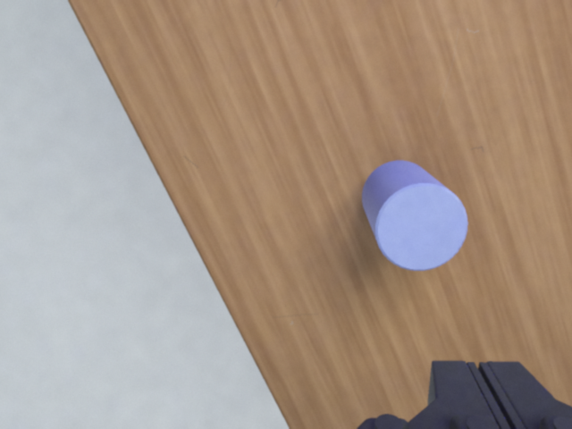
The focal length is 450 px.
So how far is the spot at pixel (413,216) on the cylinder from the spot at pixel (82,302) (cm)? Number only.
95.8
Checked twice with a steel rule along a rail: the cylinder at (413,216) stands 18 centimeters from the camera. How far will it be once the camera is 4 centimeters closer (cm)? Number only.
14
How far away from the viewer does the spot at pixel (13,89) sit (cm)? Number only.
85.3
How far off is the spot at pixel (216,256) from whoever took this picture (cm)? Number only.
25
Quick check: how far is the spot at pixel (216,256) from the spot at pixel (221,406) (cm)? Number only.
88.4
